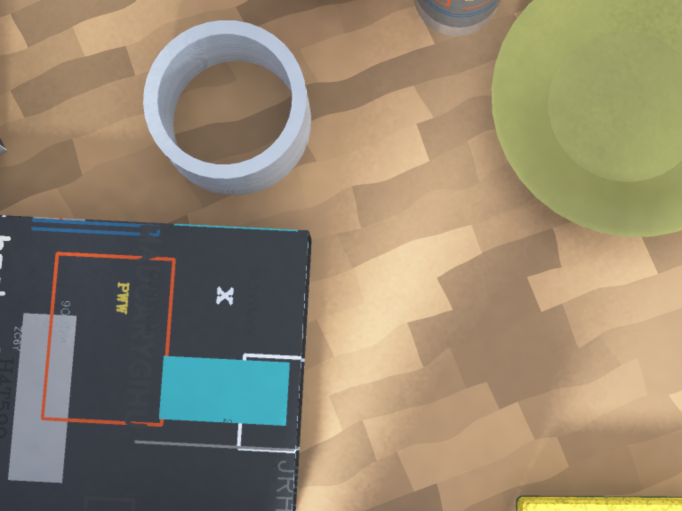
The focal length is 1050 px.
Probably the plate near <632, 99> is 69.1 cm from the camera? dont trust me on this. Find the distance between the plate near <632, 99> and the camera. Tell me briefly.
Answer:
Its depth is about 63.1 cm.
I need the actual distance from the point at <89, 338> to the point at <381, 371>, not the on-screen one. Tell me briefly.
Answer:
roughly 16.8 cm
